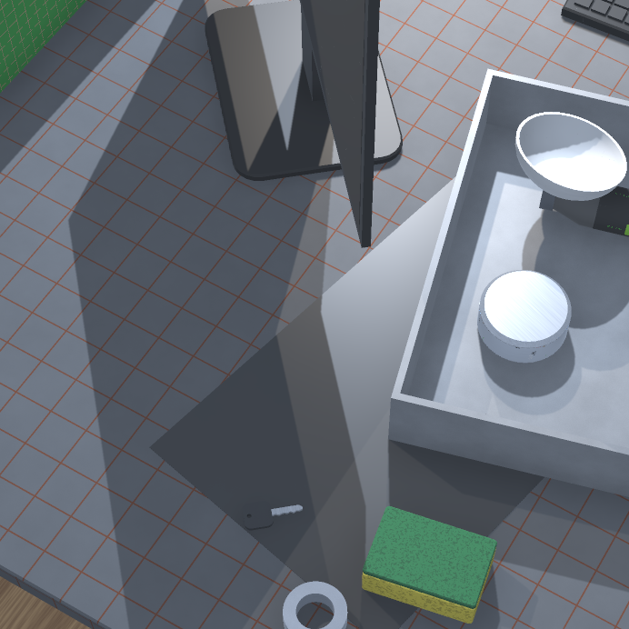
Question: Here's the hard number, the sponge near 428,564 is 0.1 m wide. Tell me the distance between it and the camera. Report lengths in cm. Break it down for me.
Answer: Actual span ≈ 10.0 cm (as stated)
Edge pixels: (372, 546), (485, 582)
Span in the image = √((485 − 372)² + (582 − 546)²) = 119 px
Focal length ≈ 1540 px
Distance = focal length × actual span ÷ span in the image = 1540 × 10.0 ÷ 119 = 129.4 cm
